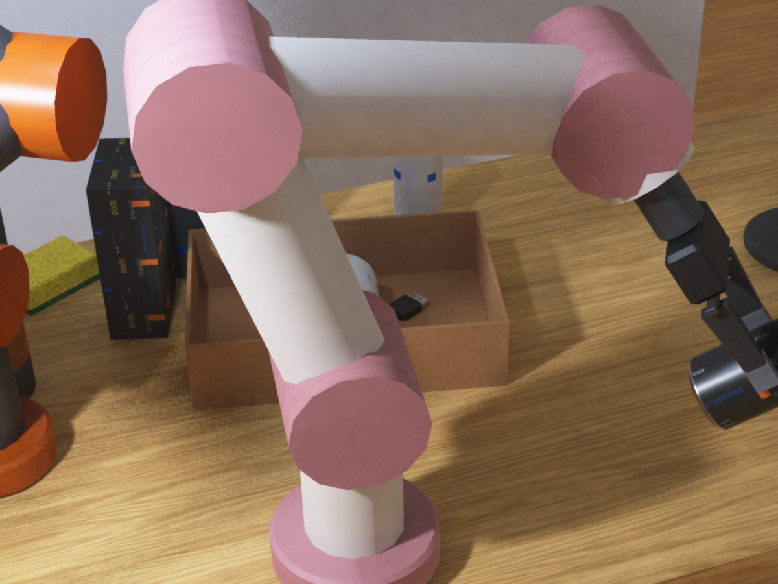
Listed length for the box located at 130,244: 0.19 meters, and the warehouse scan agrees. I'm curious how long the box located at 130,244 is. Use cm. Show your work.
Actual size ≈ 19.0 cm (your figure)
There's nothing to calculate: the length is 19.0 cm.
